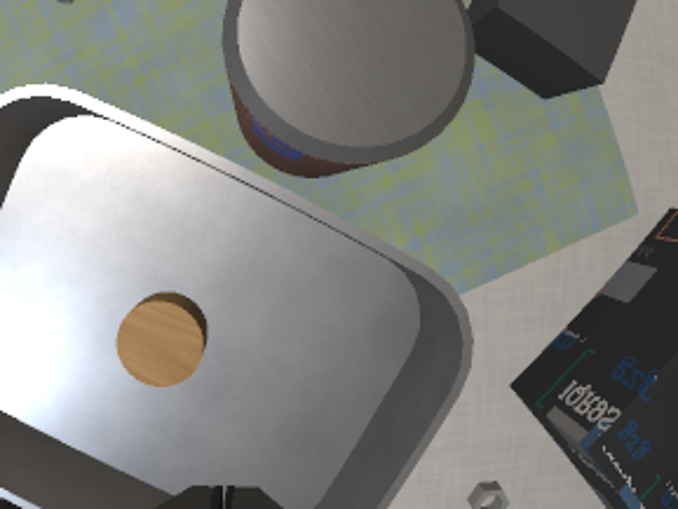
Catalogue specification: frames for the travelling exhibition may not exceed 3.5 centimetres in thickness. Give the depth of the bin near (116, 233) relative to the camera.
25 centimetres.
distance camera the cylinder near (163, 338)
23 centimetres.
